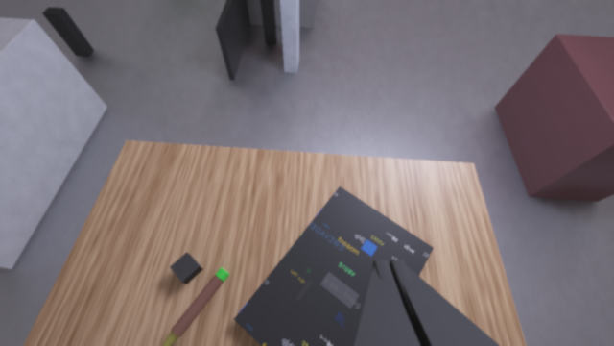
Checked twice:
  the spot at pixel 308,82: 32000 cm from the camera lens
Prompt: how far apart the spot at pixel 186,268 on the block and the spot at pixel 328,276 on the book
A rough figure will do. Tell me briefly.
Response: Around 19 cm, point to point.

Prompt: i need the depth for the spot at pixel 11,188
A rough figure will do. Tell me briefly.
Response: 109 cm or so.

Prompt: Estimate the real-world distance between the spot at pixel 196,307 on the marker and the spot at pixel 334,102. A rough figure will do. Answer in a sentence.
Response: They're about 143 cm apart.

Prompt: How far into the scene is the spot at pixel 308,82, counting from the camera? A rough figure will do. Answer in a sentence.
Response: About 171 cm, going by the photo. Is 32000 cm a typo?

